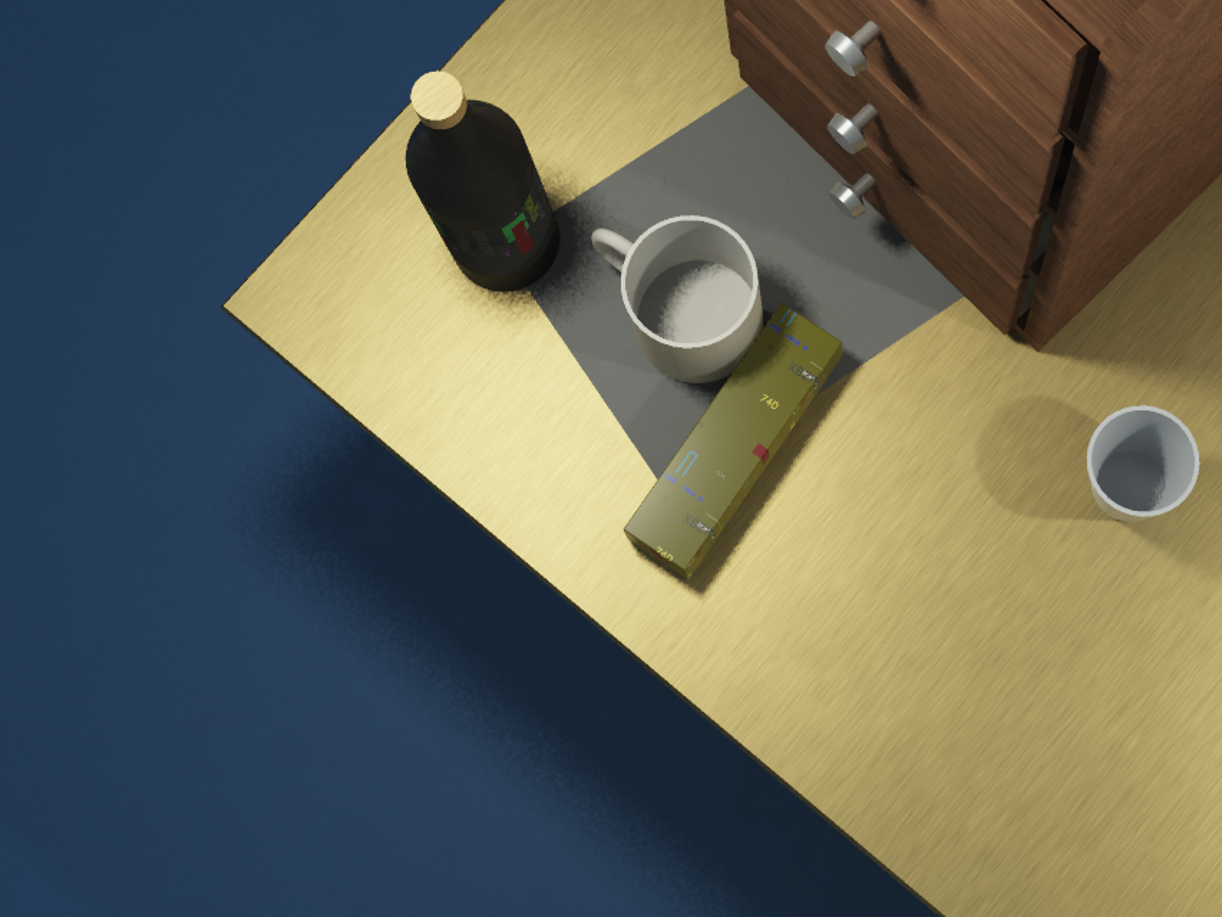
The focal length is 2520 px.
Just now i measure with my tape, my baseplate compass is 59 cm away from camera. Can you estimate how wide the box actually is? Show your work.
Depth ≈ 168.8 cm
Edge pixels: (701, 417), (767, 463)
Apparent size = √((767 - 701)² + (463 - 417)²) = 80 px
Real size = depth · apparent size / focal length = 168.8 · 80 / 2520 = 5.4 cm
